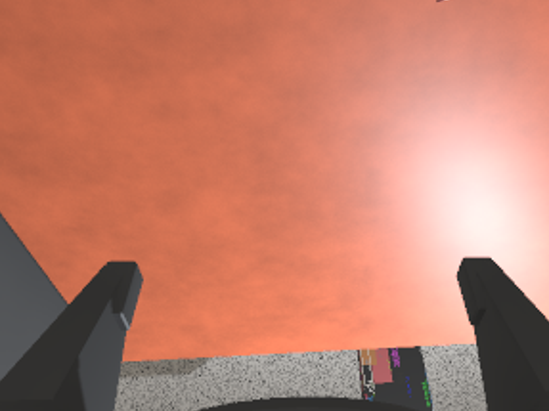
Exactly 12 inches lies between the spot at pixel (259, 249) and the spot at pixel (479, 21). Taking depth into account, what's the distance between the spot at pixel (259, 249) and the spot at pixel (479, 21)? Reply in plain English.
I get 12 inches.
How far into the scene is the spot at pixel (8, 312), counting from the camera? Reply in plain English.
The depth is 20.4 inches.
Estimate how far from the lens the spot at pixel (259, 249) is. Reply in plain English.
It's 20 inches away.
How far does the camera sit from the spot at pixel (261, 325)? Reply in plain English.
24.7 inches from the camera.
